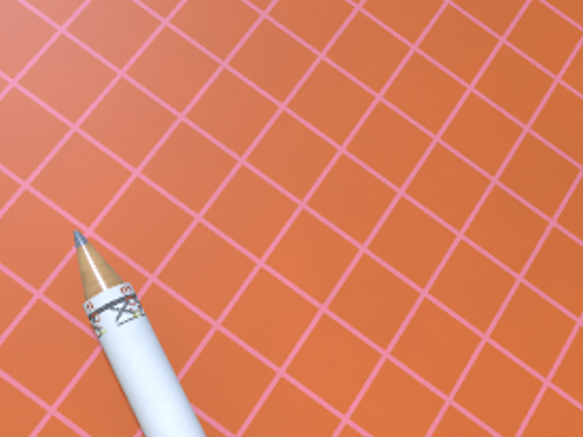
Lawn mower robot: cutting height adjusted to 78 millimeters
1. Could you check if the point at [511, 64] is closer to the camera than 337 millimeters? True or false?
True
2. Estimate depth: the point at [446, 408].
181 millimeters
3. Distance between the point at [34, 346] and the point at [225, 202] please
68 millimeters
